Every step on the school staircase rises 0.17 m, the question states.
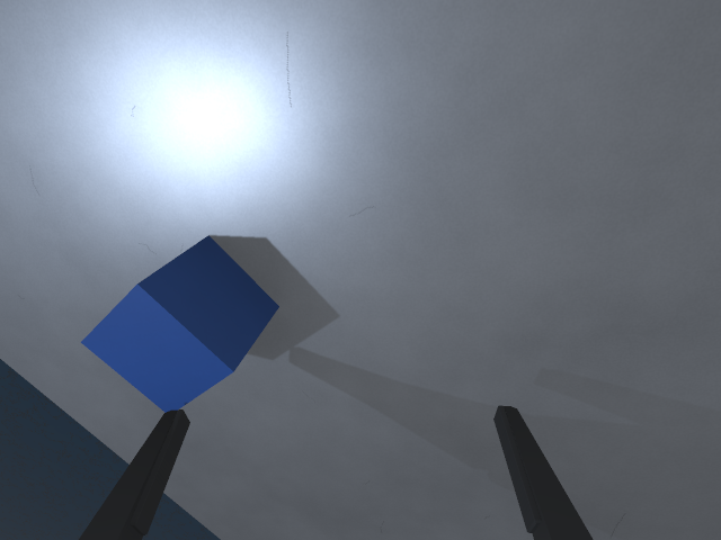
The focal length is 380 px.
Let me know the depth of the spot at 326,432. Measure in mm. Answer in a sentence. In camera coordinates, the spot at 326,432 has a depth of 177 mm.
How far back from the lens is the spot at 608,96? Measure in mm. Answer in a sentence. The spot at 608,96 has a depth from the camera of 97 mm.
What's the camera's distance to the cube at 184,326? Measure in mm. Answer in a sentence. The camera is separated from the cube at 184,326 by 111 mm.
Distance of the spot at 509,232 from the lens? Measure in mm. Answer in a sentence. The camera sees the spot at 509,232 at a depth of 118 mm.
